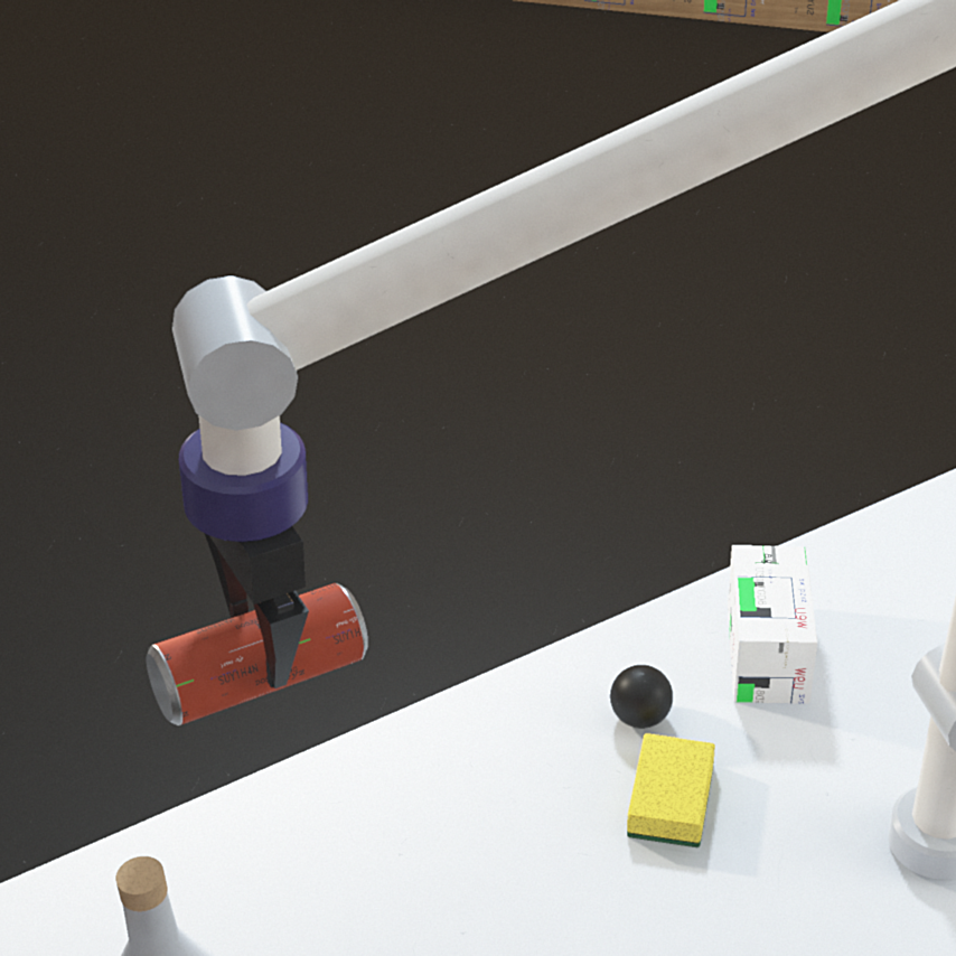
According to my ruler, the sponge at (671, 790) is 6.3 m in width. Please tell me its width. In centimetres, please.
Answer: 6.3 m can't be right. It looks like about 6.3 cm.
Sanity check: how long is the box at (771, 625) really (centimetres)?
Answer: roughly 14.6 cm
